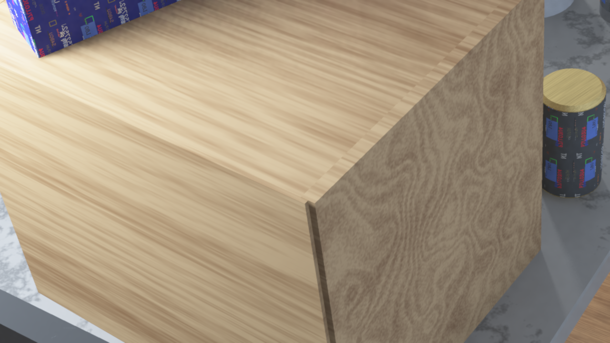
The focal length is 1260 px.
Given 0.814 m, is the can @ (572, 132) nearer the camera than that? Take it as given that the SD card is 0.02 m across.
no
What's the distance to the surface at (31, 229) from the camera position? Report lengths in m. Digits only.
1.184
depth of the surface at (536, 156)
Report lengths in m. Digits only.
1.141
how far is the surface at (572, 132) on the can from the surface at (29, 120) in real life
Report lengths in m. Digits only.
0.517
